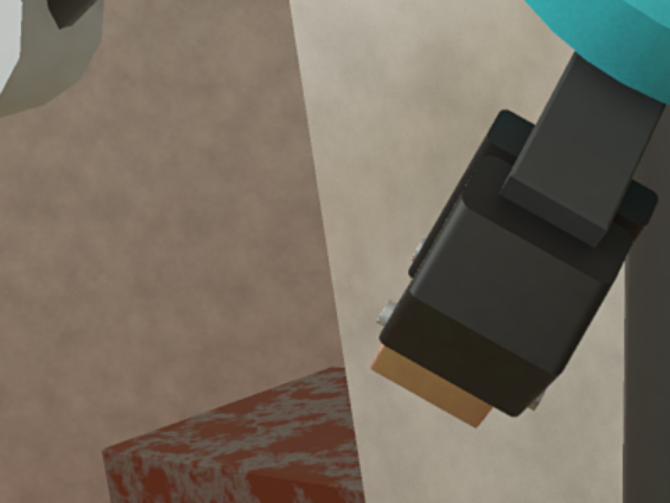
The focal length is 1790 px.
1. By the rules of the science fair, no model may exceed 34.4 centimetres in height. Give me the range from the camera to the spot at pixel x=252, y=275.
Roughly 364.2 centimetres from the viewpoint.
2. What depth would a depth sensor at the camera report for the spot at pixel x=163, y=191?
Around 363.6 centimetres.
